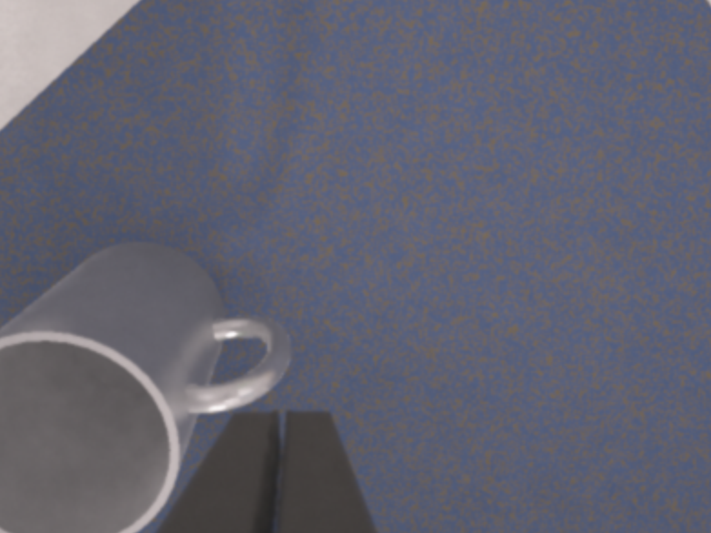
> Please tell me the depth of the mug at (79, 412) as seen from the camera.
29.2 centimetres
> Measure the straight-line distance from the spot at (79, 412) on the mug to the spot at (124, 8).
18.8 centimetres
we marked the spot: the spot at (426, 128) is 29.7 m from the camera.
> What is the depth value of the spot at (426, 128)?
I think there's been a mix-up: it looks like 29.7 centimetres, not 29.7 m.
